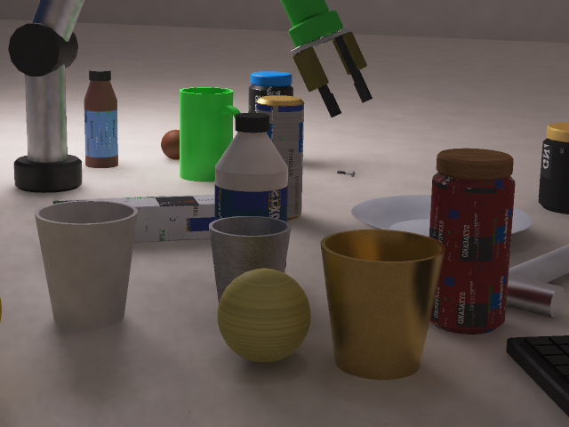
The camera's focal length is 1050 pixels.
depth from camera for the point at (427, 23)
Roughly 3.945 meters.
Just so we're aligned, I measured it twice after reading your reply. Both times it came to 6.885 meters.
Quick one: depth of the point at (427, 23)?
6.885 meters.
